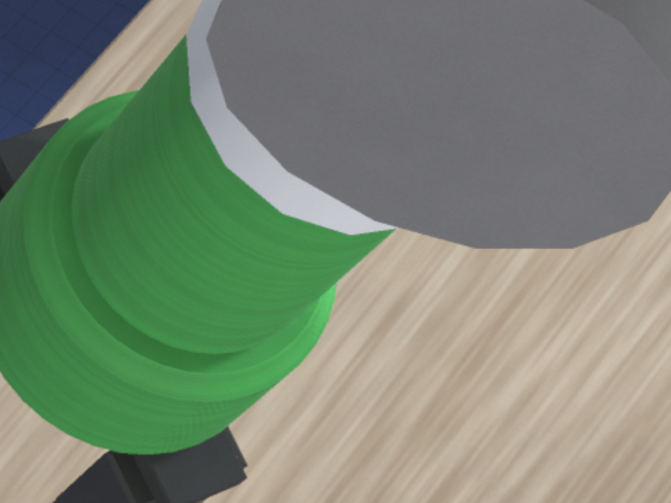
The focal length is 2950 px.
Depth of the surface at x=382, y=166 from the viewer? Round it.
approximately 0.48 meters
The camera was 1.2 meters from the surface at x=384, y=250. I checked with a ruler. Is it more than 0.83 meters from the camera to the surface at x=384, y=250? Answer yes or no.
yes
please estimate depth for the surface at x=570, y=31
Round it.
approximately 0.44 meters
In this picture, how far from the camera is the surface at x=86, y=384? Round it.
approximately 0.6 meters
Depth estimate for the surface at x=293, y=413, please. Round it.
approximately 1.16 meters
